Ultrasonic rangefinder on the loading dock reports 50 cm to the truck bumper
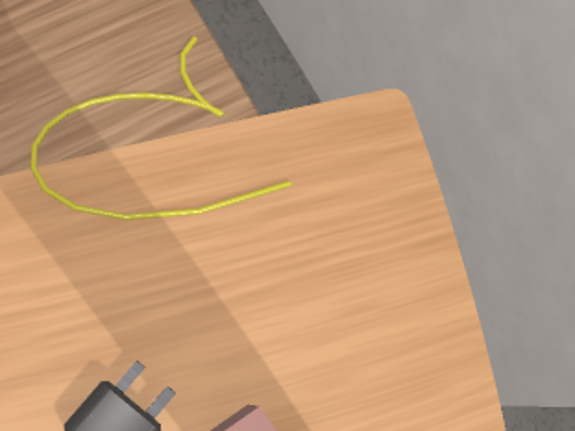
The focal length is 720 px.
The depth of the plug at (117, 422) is 36 cm.
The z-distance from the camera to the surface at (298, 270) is 43 cm.
